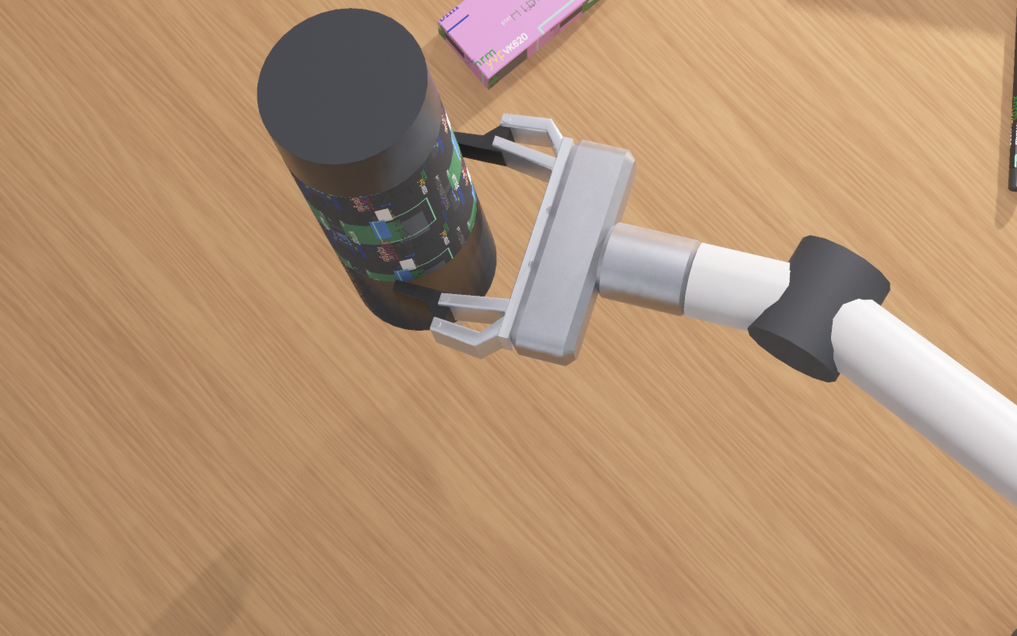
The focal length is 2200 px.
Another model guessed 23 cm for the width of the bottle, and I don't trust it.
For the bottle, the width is 8.6 cm.
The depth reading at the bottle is 109.5 cm.
